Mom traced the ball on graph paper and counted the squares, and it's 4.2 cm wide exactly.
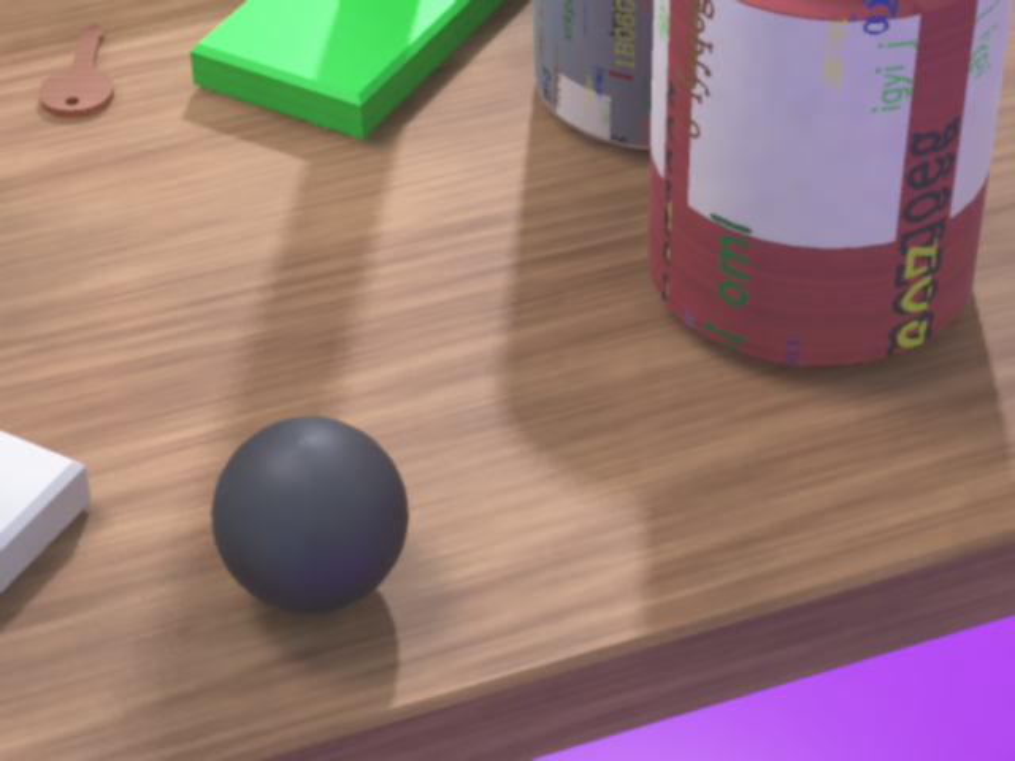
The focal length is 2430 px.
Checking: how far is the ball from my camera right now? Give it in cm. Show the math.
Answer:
True size = 4.2 cm, as given
Edges: (240, 584), (379, 445)
Size in the image = √((379 - 240)² + (584 - 445)²) = 197 px
Distance = focal length × true size / size in the image = 2430 × 4.2 / 197 = 51.8 cm
